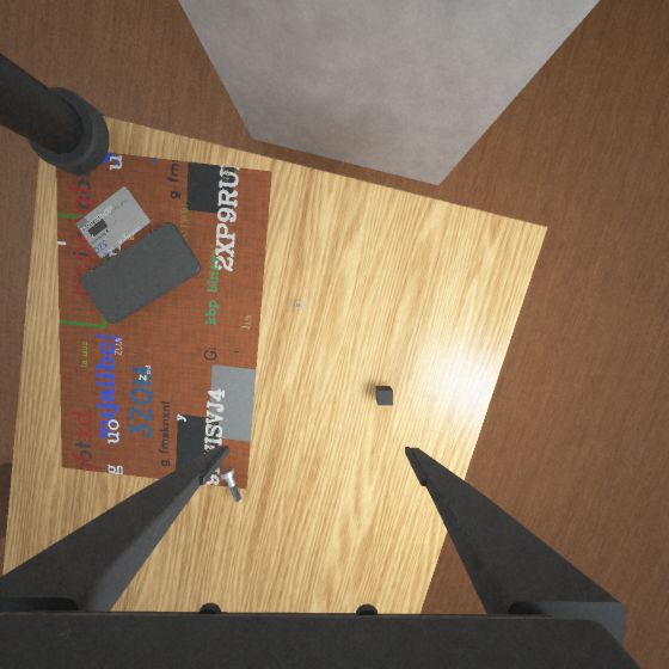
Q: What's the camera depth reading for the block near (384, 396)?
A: 35.7 cm
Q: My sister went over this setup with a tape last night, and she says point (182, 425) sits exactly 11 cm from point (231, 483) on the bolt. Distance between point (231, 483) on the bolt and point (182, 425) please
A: 11 cm
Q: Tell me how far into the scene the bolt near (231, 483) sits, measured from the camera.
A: 38.6 cm
